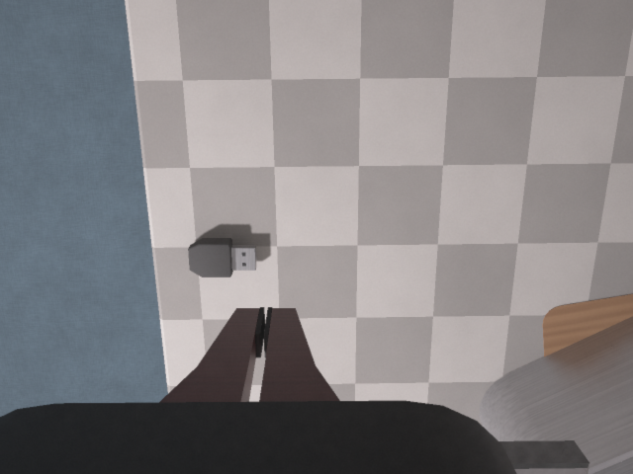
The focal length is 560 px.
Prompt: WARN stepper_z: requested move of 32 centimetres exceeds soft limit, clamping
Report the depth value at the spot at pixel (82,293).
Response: Around 106.9 centimetres.

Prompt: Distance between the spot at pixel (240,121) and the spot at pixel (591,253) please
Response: Around 18.8 centimetres.

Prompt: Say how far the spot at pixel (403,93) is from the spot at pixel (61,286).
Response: Around 97.3 centimetres.

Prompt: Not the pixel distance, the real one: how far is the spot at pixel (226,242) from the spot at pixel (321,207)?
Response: Around 5 centimetres.

